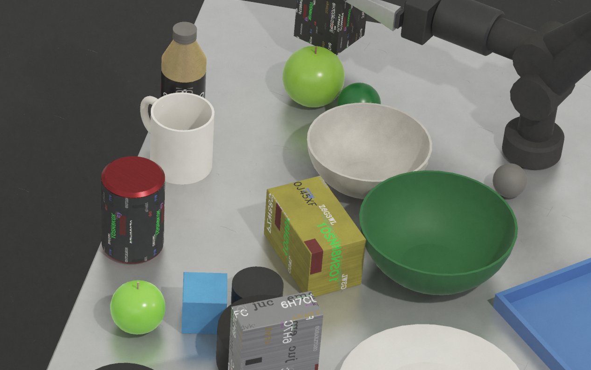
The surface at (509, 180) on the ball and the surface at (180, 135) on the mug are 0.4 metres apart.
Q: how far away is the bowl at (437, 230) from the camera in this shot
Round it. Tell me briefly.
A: Depth: 2.3 metres.
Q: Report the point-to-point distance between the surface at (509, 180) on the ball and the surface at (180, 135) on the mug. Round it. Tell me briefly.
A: Using the given value, 0.4 metres.
